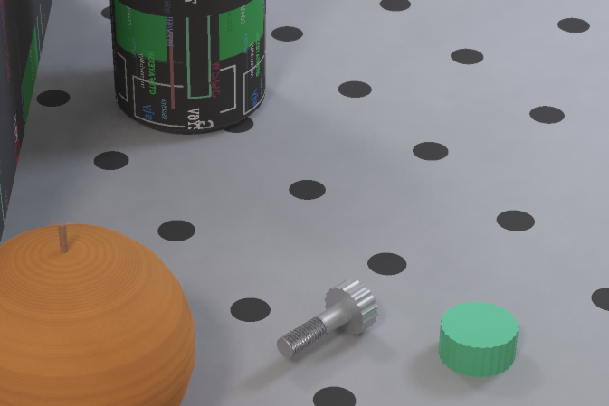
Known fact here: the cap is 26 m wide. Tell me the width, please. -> 26 m can't be right. It looks like about 26 mm.
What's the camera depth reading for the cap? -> 610 mm.
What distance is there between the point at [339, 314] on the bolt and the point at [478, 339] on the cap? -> 50 mm.
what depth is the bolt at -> 624 mm.
